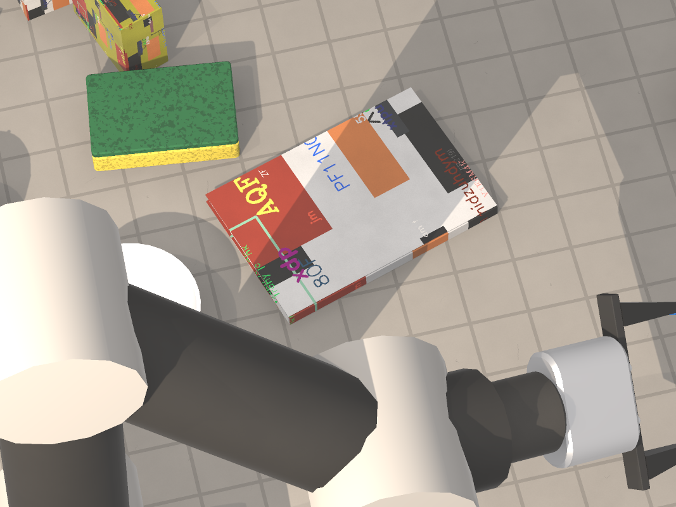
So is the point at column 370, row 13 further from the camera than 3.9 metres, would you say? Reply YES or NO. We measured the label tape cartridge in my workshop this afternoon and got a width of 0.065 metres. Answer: NO.
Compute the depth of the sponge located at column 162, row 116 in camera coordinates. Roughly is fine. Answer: 2.5 metres.
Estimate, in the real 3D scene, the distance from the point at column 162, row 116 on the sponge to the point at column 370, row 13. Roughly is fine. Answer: 0.2 metres.
